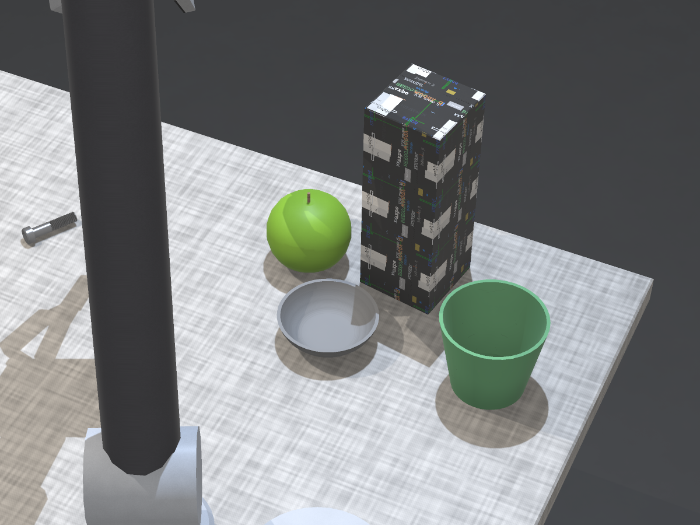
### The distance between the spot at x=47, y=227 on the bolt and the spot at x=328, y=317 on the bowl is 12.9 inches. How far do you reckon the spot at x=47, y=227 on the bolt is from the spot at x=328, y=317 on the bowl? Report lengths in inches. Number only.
12.9

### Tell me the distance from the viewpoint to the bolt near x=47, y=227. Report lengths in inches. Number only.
68.5

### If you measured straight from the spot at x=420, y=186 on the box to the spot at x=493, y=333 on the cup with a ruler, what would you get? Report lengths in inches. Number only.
6.7

